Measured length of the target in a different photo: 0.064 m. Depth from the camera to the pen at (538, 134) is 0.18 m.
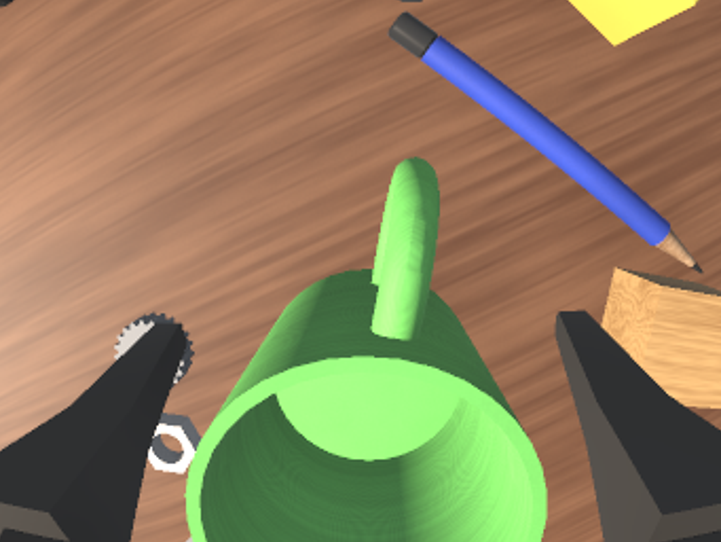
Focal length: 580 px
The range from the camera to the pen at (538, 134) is 0.18 m.
